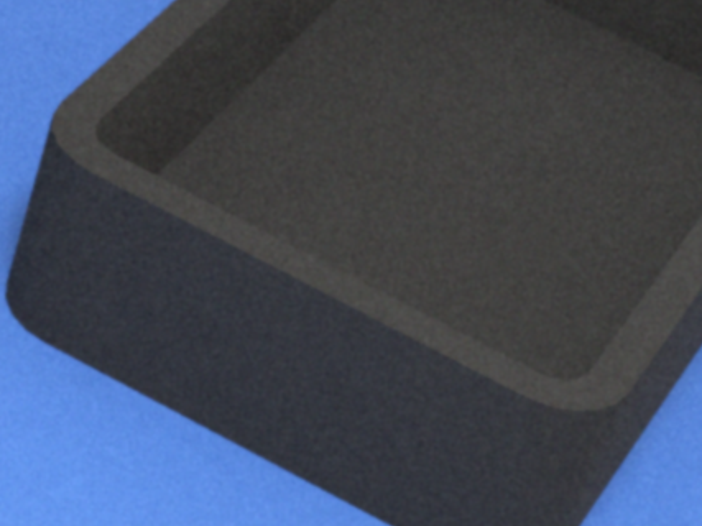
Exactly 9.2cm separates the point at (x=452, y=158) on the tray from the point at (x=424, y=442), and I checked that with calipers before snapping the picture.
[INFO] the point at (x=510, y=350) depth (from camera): 52.8cm
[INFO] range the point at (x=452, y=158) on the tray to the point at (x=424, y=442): 9.2cm
